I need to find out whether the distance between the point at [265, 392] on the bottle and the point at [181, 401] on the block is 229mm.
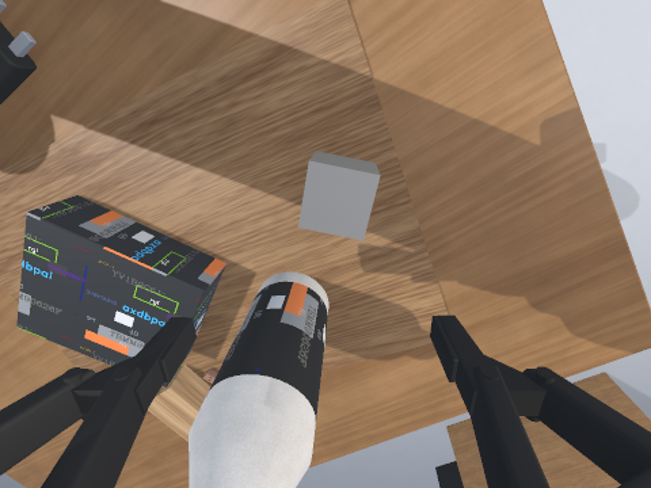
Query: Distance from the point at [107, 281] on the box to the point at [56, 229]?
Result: 44mm.
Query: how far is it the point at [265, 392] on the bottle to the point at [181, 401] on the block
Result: 179mm.
